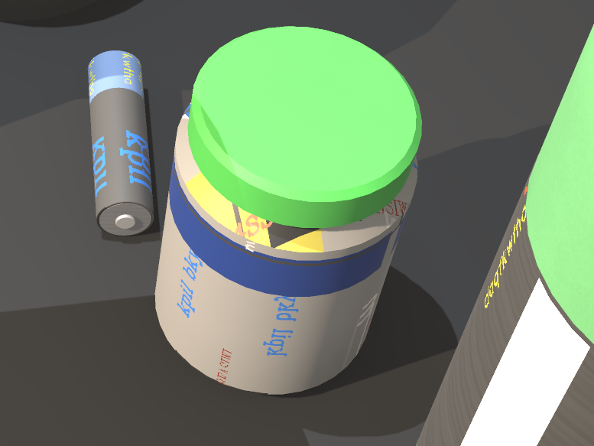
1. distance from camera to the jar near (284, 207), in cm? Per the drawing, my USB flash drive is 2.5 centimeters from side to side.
40.5 centimeters.
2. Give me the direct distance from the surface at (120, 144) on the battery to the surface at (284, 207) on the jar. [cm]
11.6 centimeters.
